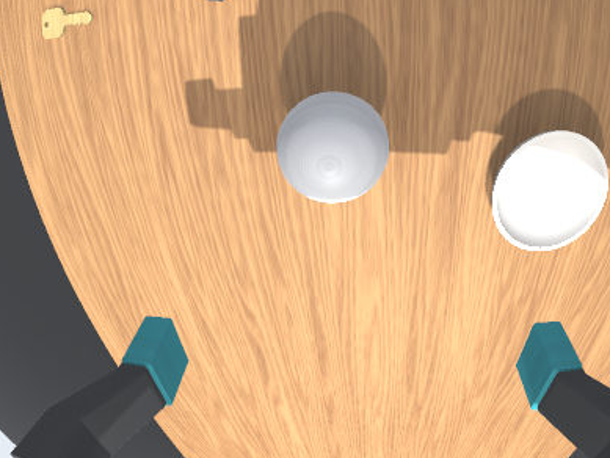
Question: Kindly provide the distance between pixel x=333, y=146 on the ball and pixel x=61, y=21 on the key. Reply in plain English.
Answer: Going straight from pixel x=333, y=146 on the ball to pixel x=61, y=21 on the key covers 20 cm.

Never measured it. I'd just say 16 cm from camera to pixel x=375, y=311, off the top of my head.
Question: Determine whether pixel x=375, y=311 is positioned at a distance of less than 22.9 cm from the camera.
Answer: No

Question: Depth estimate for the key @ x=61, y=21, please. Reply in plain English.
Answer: The z-distance from the camera to the key @ x=61, y=21 is 18.9 cm.

